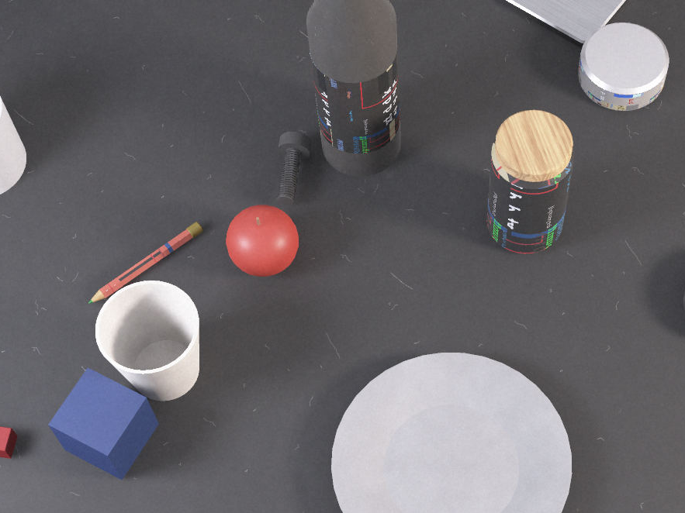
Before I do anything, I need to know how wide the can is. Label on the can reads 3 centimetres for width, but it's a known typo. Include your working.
Distance from the camera ≈ 135.2 cm
Edges: (580, 58), (665, 75)
Size in pixels = sqrt((665 - 580)^2 + (75 - 58)^2) = 87 px
Focal length ≈ 1410 px
Actual size = distance from the camera * size in pixels / focal length = 135.2 * 87 / 1410 = 8.3 cm
